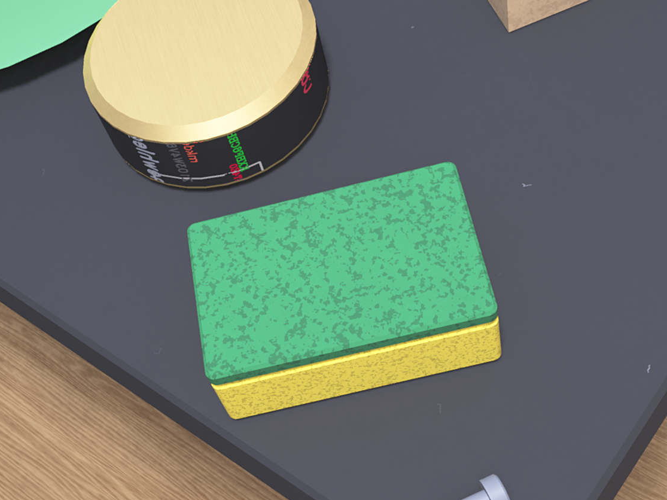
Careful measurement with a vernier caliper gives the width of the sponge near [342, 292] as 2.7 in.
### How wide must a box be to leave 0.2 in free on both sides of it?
3.1 in

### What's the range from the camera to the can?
12.3 in

